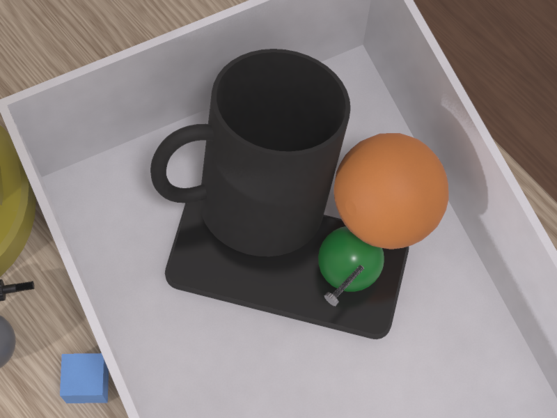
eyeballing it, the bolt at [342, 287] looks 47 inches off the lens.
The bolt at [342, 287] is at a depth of 28.2 inches.
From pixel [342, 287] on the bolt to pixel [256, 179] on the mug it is 3.6 inches.
